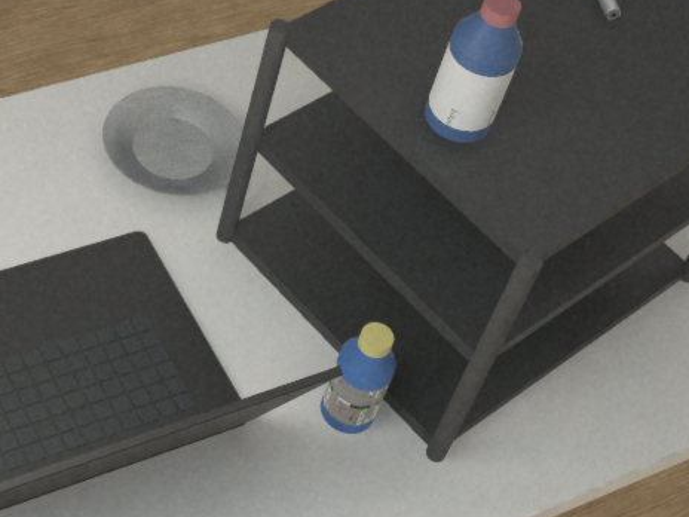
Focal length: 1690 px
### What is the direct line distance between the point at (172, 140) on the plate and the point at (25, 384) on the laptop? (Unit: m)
Estimated: 0.36 m.

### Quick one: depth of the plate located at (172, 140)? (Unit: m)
Around 1.78 m.

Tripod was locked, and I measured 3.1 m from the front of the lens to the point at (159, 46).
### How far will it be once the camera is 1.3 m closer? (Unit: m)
That comes to 1.8 m.

